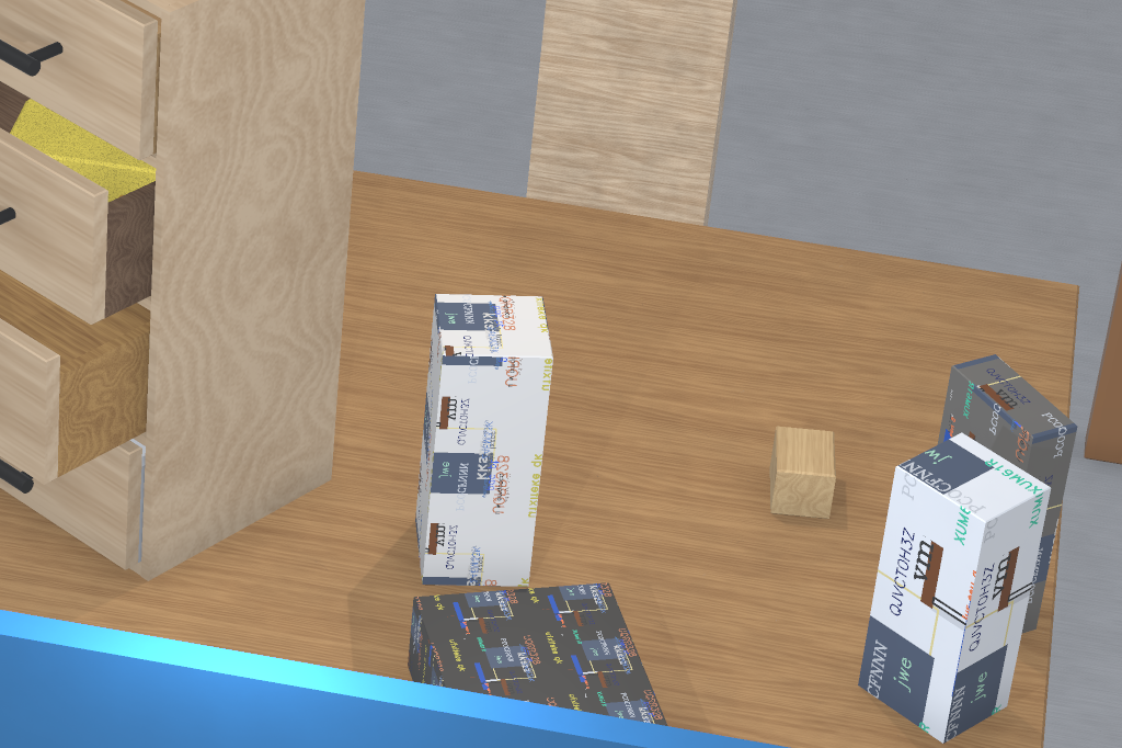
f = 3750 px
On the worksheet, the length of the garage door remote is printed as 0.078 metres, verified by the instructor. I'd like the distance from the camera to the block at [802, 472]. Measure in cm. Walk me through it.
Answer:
Real size: about 6.5 cm
Edge pixels: (798, 516), (807, 429)
Size in pixels = sqrt((807 - 798)^2 + (516 - 429)^2) = 87 px
Depth = focal length * real size / size in pixels = 3750 * 6.5 / 87 = 280.2 cm
